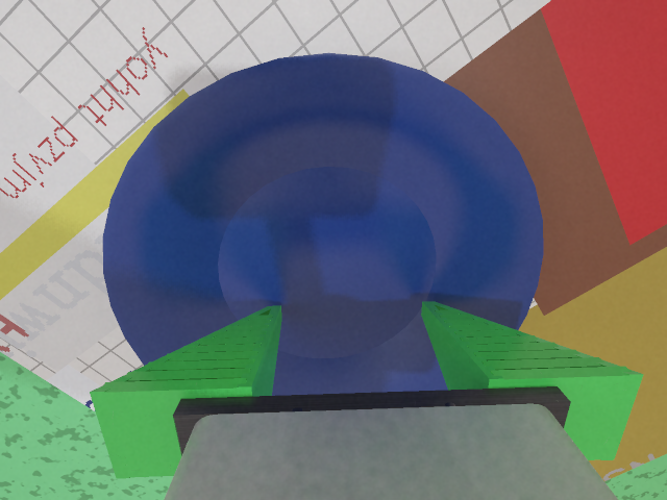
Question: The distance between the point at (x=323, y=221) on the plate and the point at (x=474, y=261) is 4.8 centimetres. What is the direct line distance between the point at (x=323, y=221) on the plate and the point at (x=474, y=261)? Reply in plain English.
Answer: 4.8 centimetres

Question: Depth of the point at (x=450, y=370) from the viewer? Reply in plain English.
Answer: The depth is 9.1 centimetres.

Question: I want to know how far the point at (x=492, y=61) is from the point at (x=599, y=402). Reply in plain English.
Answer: 8.4 centimetres

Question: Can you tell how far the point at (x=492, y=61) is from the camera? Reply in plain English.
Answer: 9.5 centimetres.

